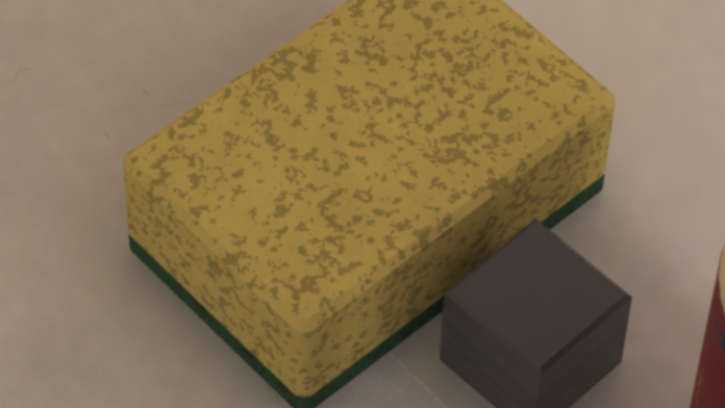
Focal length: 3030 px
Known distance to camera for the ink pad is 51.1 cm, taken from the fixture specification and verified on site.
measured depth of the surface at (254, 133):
72.2 cm
